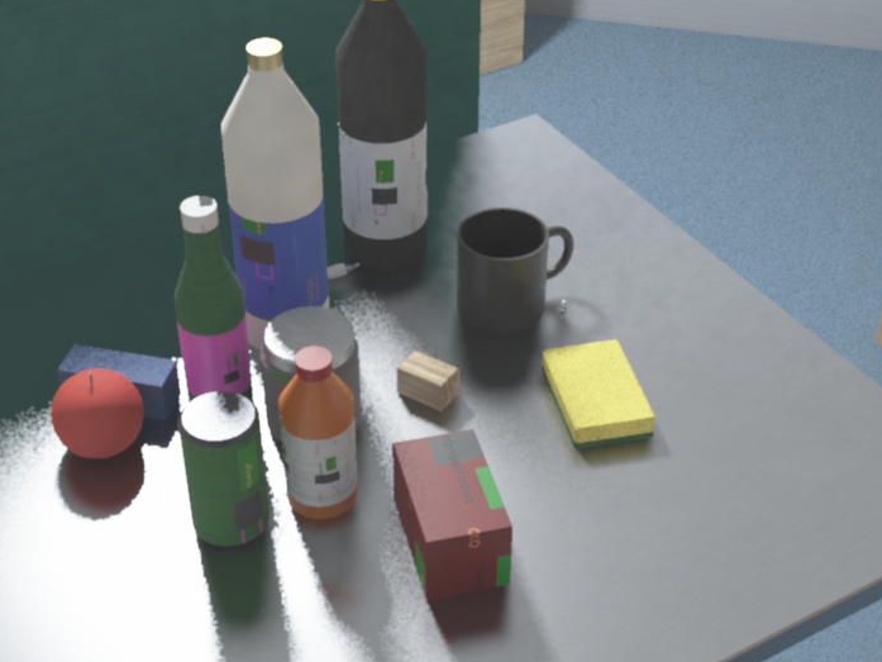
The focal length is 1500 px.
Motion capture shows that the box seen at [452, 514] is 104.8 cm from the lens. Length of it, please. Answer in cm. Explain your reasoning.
Distance = 104.8 cm, as given
Endpoints: (428, 437), (477, 588)
Span in pixels = sqrt((477 - 428)^2 + (588 - 437)^2) = 159 px
Actual span = distance * span in pixels / focal length = 104.8 * 159 / 1500 = 11.1 cm
